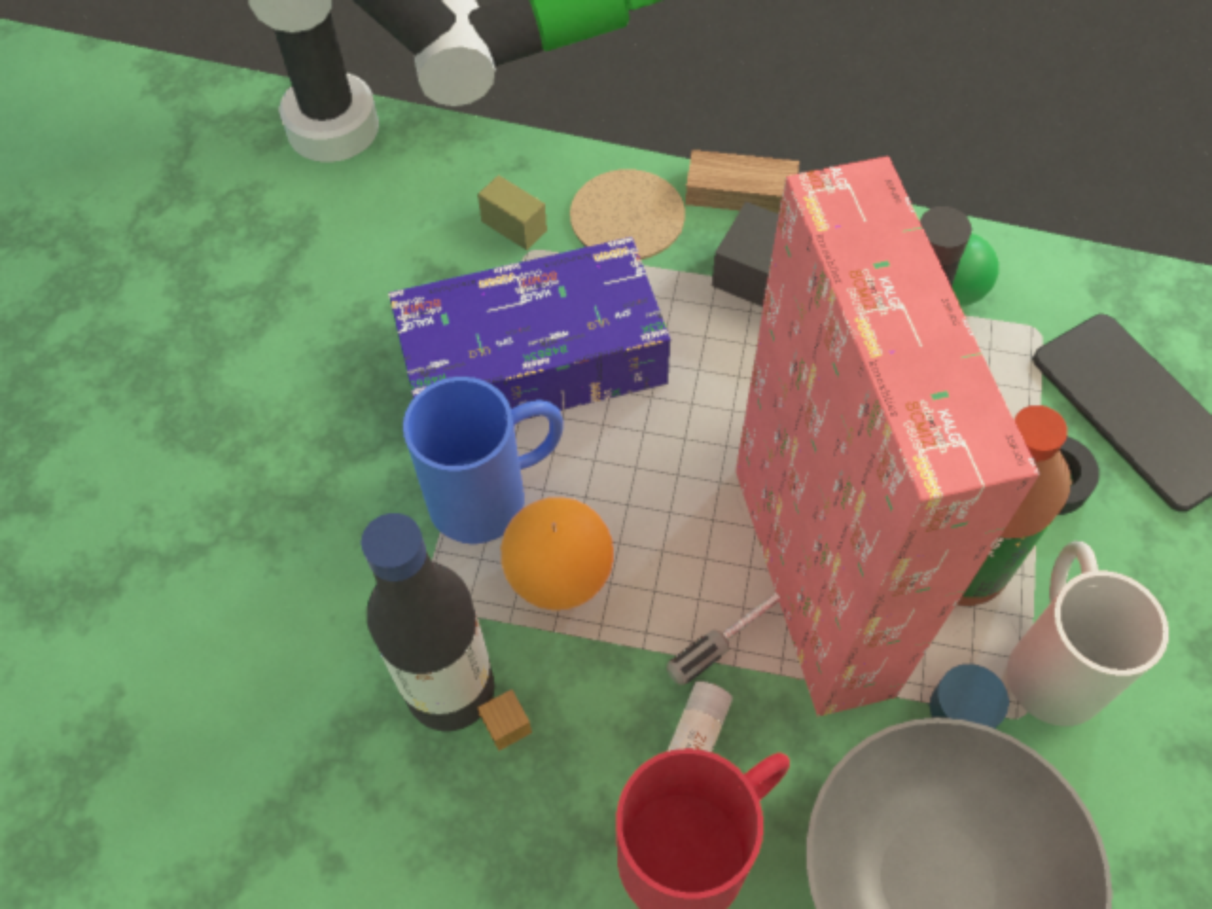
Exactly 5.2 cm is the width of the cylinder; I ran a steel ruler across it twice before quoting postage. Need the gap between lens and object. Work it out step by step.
Physical size ≈ 5.2 cm (as stated)
Edge pixels: (936, 687), (1009, 701)
Size in pixels = √((1009 - 936)² + (701 - 687)²) = 74 px
Focal length ≈ 1200 px
Distance from the camera = focal length × physical size / size in pixels = 1200 × 5.2 / 74 = 84.3 cm
